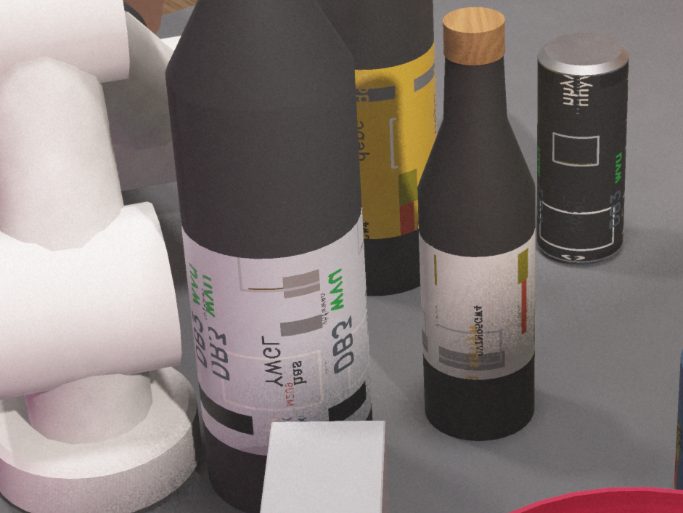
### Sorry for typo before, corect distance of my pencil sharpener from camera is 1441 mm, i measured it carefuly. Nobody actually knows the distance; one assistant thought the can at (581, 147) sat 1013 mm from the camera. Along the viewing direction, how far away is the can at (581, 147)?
It's roughly 1116 mm from the lens.

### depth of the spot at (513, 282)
970 mm.

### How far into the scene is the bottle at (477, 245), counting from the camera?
Around 953 mm.

